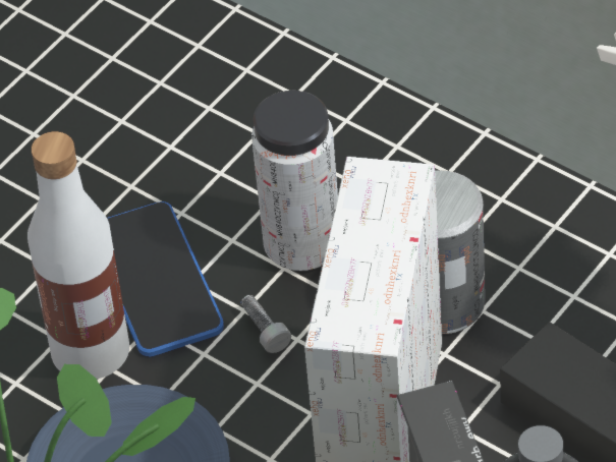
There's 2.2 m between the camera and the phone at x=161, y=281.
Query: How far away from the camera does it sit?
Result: No need to estimate: it's 2.2 m.
